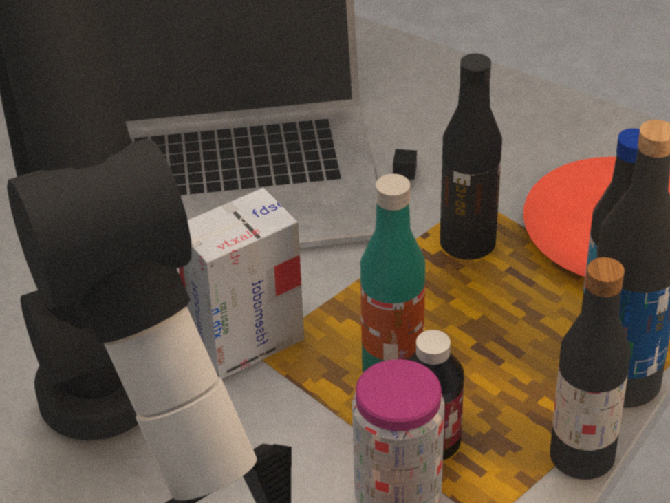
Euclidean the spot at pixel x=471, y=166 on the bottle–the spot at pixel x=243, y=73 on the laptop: 0.36 m
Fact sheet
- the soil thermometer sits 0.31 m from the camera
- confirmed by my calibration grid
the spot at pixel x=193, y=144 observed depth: 1.75 m
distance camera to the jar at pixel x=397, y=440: 1.27 m
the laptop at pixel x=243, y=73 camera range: 1.77 m
